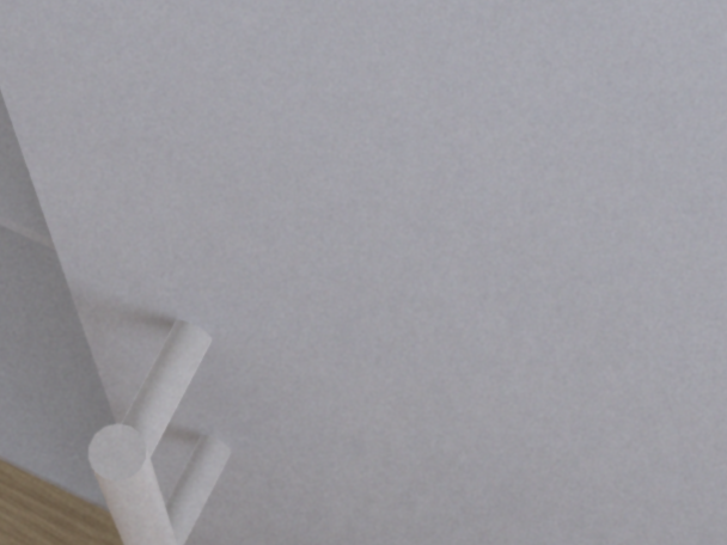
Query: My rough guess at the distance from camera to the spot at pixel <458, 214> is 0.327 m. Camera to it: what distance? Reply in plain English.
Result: Looks like 0.319 m.
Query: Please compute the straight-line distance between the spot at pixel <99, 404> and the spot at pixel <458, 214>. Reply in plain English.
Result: approx 0.459 m
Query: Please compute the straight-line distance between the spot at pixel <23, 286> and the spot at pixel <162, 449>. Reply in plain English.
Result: Looks like 0.237 m.
